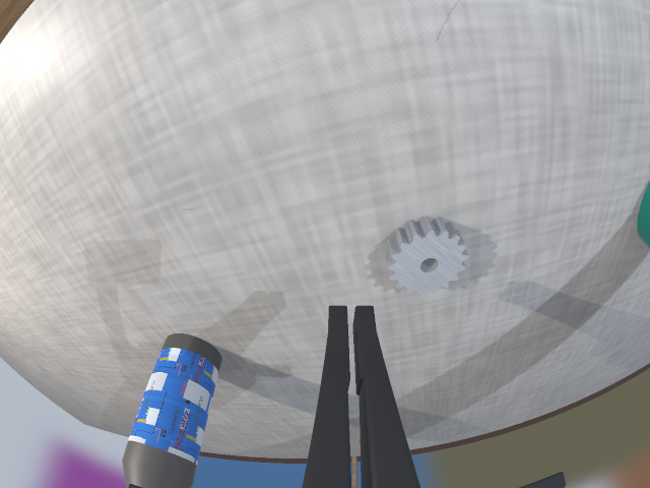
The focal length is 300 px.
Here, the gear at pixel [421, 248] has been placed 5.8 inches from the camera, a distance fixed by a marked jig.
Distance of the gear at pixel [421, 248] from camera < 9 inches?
yes
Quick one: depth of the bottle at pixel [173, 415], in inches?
about 6.6 inches
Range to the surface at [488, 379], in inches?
about 10.4 inches
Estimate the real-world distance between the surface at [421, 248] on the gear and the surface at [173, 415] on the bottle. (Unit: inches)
about 7.6 inches
